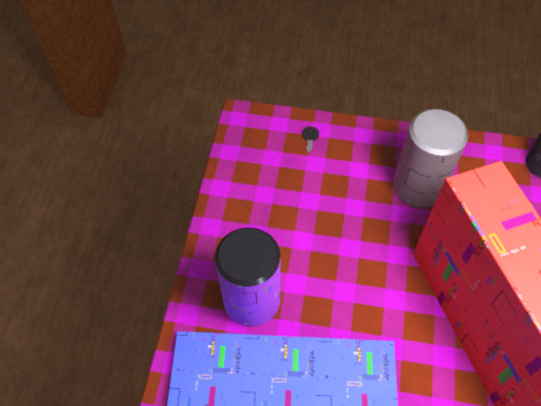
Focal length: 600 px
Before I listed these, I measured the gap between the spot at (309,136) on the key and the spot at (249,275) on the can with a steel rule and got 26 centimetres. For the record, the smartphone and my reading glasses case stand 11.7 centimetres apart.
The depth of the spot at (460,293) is 56.2 centimetres.
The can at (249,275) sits 52 centimetres from the camera.
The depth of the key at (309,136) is 72.7 centimetres.
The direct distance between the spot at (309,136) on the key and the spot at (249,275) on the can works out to 26 centimetres.
